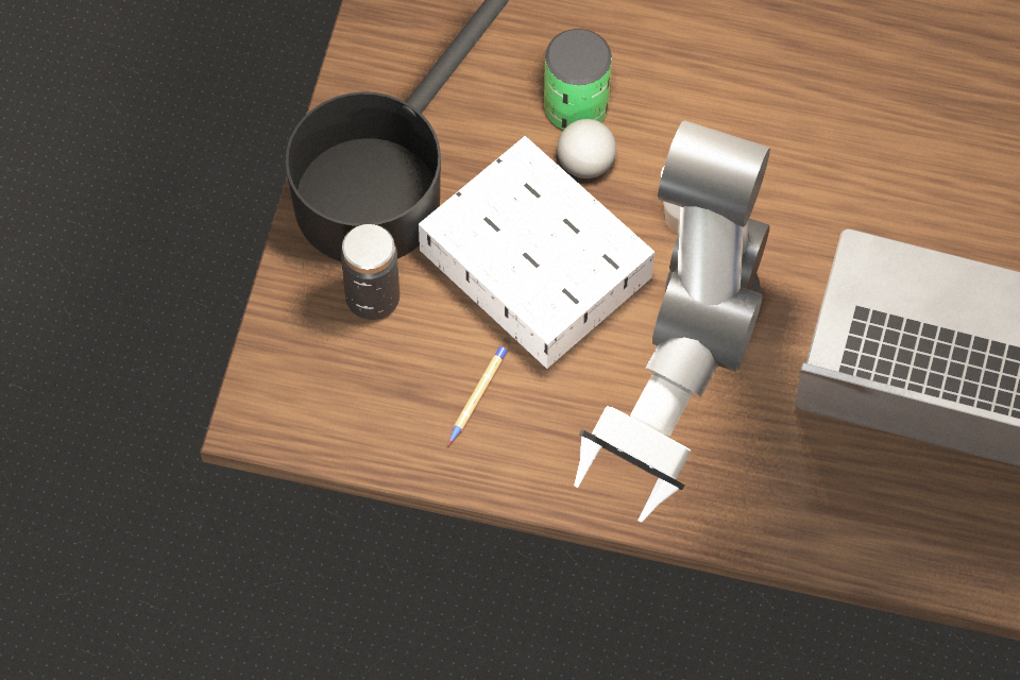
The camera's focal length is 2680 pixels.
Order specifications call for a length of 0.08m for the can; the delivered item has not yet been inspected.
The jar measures 0.06m across.
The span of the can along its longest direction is 0.1m.
